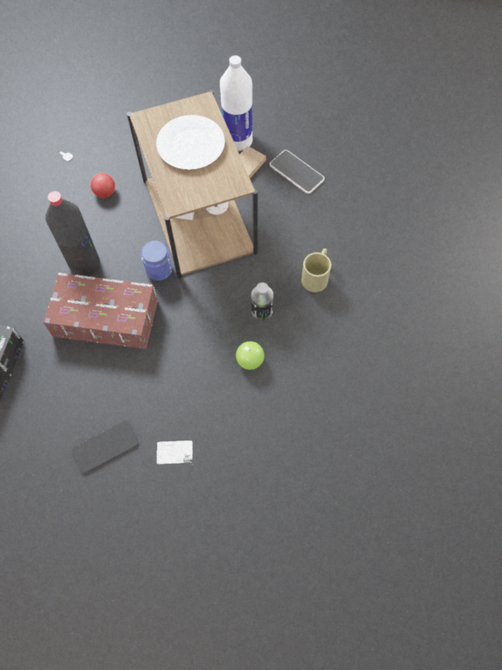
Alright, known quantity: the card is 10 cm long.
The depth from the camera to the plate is 201 cm.
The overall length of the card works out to 10 cm.
